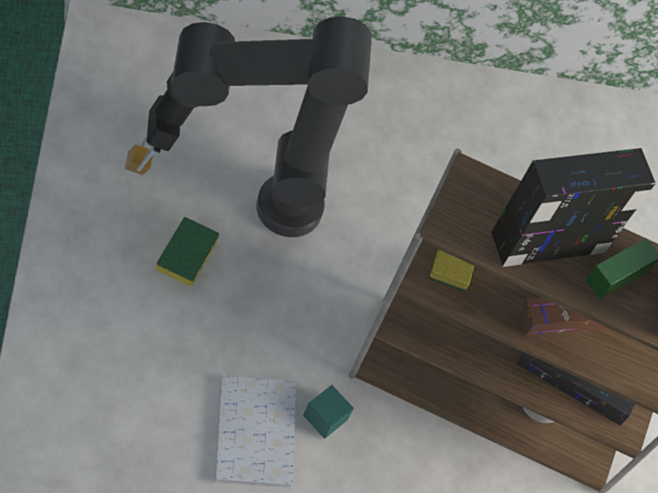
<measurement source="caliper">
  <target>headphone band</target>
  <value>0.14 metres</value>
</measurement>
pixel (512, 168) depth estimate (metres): 2.69
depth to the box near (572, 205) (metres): 1.84
